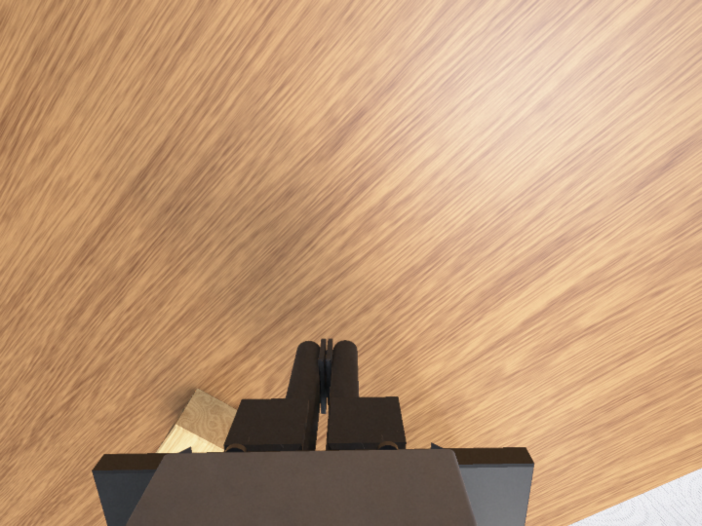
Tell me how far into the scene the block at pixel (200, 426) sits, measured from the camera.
25.8 cm

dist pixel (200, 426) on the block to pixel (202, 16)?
22.8 cm

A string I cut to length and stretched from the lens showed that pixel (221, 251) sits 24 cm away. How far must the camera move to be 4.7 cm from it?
19.3 cm

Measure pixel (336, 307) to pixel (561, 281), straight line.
12.9 cm

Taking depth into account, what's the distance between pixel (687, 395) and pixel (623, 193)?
14.6 cm

